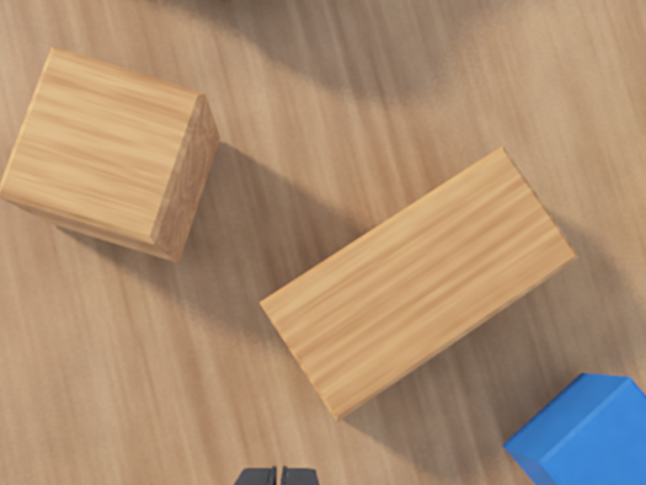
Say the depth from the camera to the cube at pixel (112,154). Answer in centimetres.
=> Maybe 16.6cm.
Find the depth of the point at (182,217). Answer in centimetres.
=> I'd estimate 18.7cm.
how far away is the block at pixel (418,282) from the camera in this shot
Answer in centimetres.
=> It's about 17.7cm away.
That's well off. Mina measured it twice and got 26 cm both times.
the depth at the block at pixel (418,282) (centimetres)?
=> That's 26cm.
